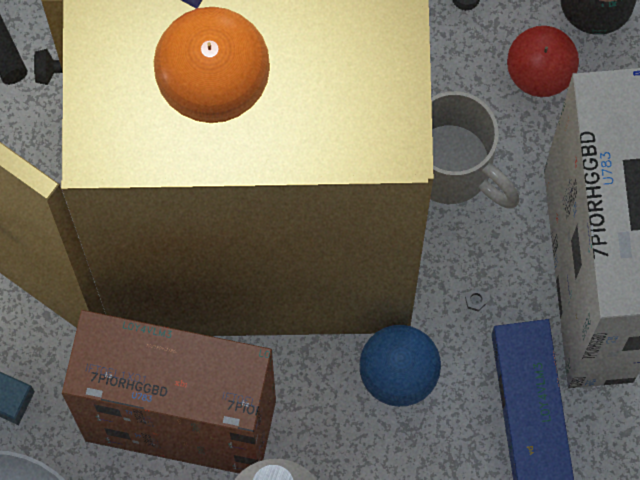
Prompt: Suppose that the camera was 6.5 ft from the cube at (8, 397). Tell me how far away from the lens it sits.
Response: 6.5 ft.

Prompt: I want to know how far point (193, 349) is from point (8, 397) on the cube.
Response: Approximately 0.7 ft.

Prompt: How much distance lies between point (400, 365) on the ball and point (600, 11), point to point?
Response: Approximately 1 ft.

